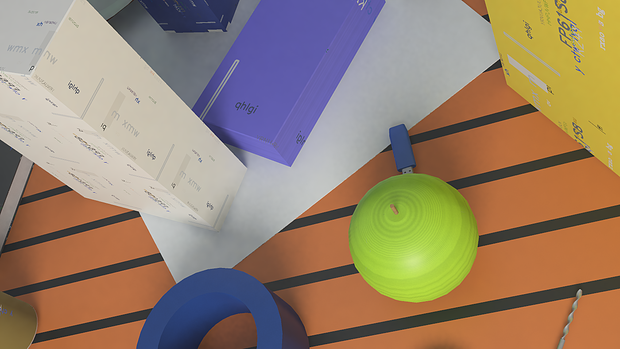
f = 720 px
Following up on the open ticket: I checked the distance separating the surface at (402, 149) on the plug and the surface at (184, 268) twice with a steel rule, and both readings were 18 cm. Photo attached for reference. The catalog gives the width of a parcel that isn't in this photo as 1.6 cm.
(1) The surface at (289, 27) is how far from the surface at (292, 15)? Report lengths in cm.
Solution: 1.2
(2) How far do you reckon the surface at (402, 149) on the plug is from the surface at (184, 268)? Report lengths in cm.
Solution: 18
